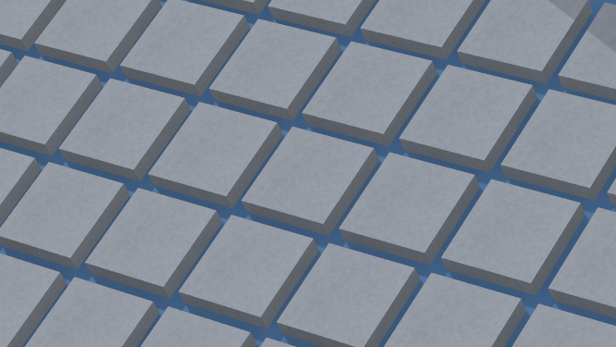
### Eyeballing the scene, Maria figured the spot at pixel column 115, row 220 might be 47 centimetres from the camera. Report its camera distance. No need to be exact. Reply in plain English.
The camera depth at the spot at pixel column 115, row 220 is 46 centimetres.

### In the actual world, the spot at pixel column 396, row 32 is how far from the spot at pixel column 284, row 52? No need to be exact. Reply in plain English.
Measured point to point, the spot at pixel column 396, row 32 and the spot at pixel column 284, row 52 are 2 centimetres apart.

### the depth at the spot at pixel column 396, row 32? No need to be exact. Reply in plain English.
Measured from the camera, the spot at pixel column 396, row 32 is 46 centimetres away.

